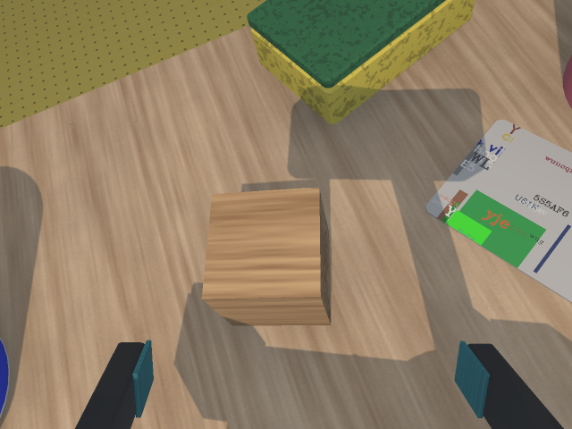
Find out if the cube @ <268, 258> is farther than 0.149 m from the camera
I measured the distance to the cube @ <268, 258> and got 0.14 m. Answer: No
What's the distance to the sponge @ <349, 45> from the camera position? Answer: 0.178 m
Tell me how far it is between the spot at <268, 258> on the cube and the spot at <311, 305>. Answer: 0.019 m
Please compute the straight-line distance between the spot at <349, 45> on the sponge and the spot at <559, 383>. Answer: 0.13 m
